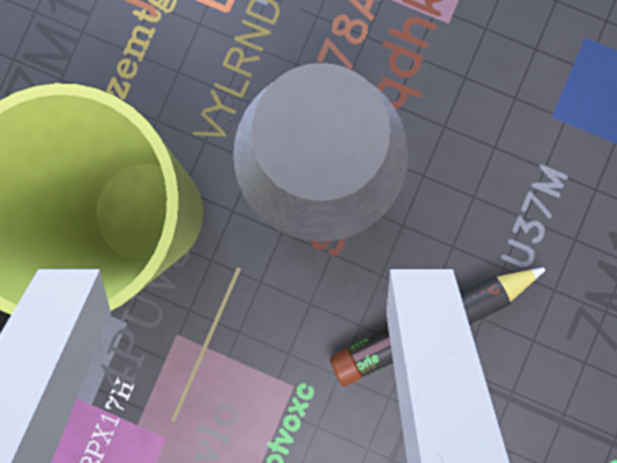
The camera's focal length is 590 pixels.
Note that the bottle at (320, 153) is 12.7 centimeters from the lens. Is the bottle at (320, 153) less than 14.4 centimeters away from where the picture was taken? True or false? True
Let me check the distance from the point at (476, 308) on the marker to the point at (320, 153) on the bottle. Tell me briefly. I get 13.2 centimeters.
